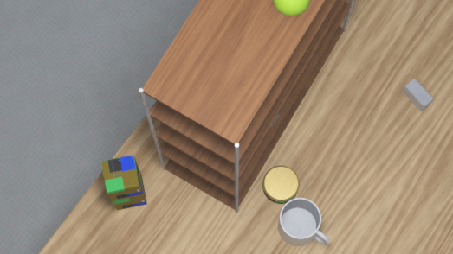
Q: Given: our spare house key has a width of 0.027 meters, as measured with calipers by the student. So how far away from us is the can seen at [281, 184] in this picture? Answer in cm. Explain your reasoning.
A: Actual size ≈ 8.3 cm
Opposite edges: (262, 184), (299, 184)
Size in the image = 299 - 262 = 37 px
Focal length ≈ 1060 px
Depth = focal length · actual size / size in the image = 1060 · 8.3 / 37 = 237.8 cm
